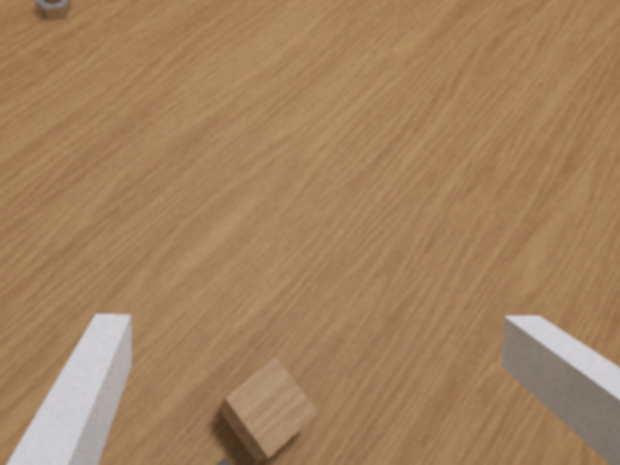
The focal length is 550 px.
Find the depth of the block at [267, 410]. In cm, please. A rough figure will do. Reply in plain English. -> 23 cm, roughly.
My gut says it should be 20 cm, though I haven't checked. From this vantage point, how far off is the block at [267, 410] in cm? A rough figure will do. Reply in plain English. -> Approximately 23 cm.
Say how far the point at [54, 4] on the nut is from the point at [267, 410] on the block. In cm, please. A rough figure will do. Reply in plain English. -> Estimated: 27 cm.
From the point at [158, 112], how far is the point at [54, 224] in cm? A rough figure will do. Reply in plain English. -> About 9 cm.
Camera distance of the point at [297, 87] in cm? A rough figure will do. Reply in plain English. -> The camera is 34 cm from the point at [297, 87].
